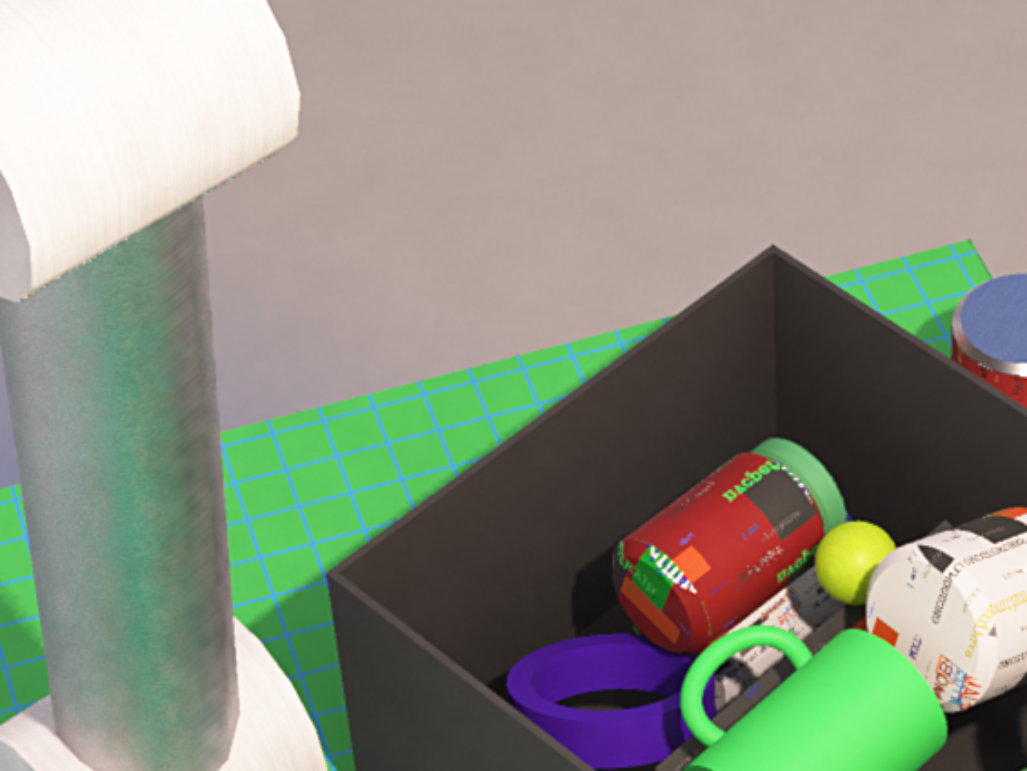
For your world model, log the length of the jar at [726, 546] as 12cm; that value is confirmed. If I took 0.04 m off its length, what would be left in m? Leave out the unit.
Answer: 0.08
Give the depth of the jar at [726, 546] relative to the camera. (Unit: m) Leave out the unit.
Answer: 1.81
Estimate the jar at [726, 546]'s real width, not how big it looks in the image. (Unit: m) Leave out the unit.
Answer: 0.07
